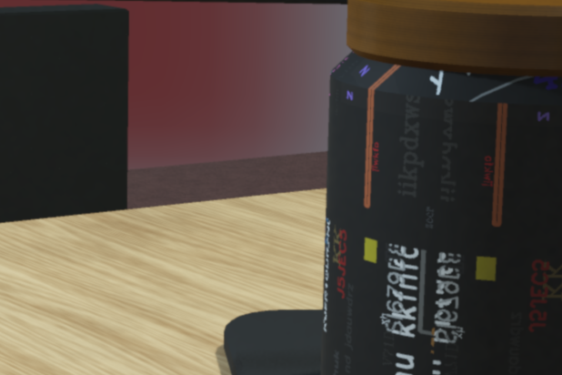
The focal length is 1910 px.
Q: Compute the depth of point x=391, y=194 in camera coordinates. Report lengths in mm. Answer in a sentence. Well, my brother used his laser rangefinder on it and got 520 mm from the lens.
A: The camera is 520 mm from point x=391, y=194.
